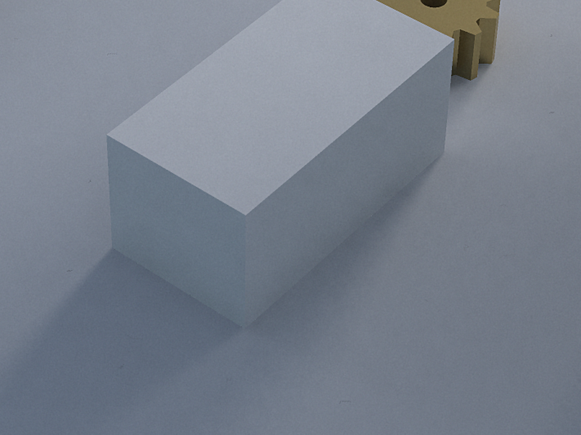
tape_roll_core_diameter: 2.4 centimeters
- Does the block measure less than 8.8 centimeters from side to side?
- Yes
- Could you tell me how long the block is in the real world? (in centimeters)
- 10.4 centimeters
